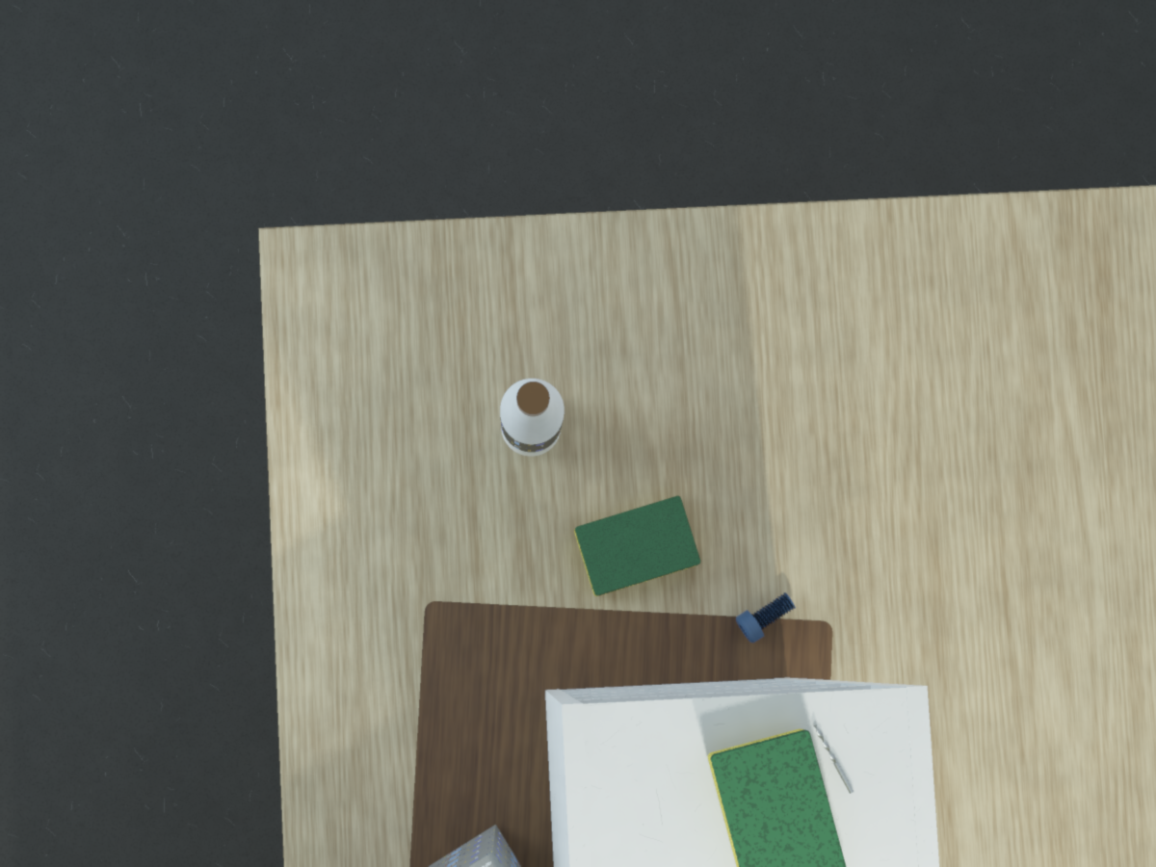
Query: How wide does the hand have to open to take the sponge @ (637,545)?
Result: 0.07 metres.
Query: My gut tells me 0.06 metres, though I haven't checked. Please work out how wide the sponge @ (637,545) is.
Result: 0.07 metres.
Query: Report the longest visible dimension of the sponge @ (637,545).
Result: 0.11 metres.
